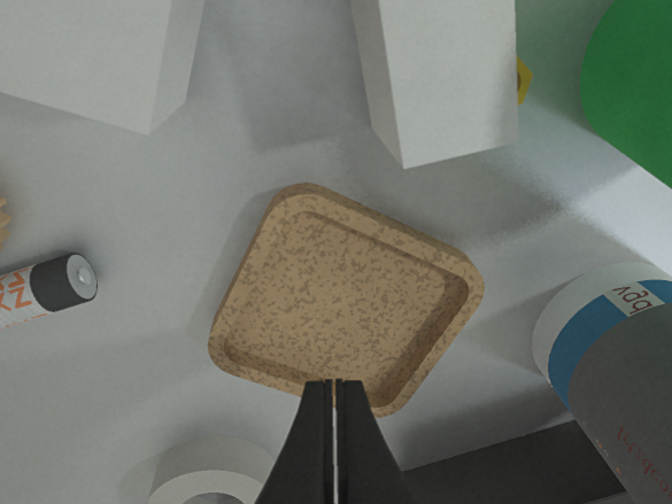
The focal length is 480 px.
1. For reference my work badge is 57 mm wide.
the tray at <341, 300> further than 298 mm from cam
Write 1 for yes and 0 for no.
0
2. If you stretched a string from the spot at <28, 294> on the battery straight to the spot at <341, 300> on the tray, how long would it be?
111 mm
